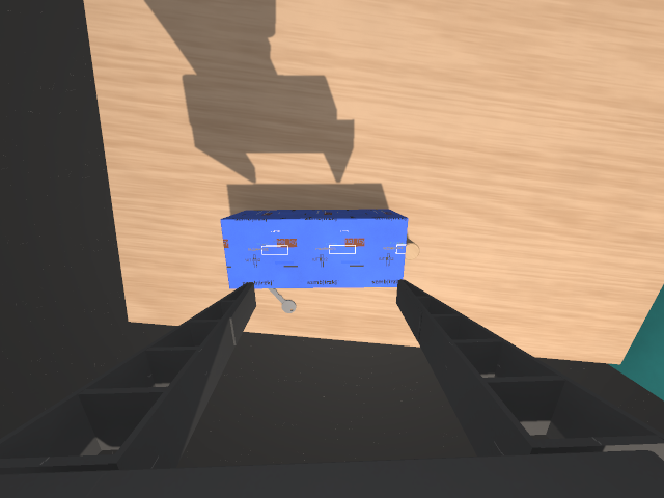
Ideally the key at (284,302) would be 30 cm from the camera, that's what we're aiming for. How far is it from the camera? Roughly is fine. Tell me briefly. About 35 cm.
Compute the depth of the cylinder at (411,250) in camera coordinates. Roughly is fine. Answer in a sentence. The depth is 29 cm.
